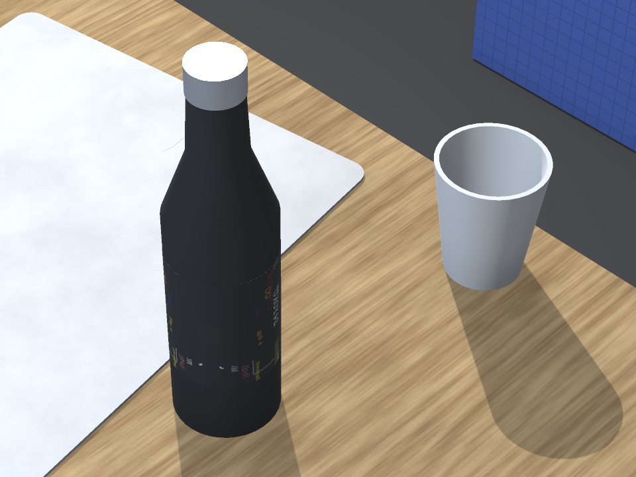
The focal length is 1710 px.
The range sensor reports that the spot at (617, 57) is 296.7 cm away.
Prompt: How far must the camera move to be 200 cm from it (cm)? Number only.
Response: 96.7

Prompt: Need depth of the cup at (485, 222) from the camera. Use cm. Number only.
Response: 126.8

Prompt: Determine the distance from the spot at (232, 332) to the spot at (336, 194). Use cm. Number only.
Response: 28.8

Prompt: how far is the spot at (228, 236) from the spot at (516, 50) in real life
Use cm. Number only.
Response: 212.5

